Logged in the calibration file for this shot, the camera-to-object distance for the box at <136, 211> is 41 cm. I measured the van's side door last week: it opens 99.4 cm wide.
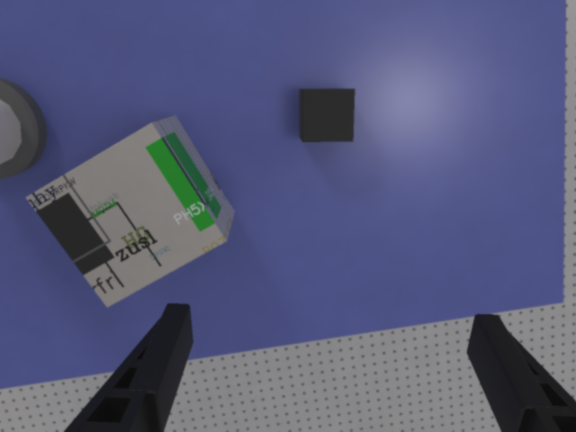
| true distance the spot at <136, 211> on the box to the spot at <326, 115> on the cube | 19.7 cm |
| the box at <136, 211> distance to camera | 41 cm |
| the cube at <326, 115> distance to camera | 45.1 cm |
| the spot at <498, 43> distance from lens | 48.8 cm |
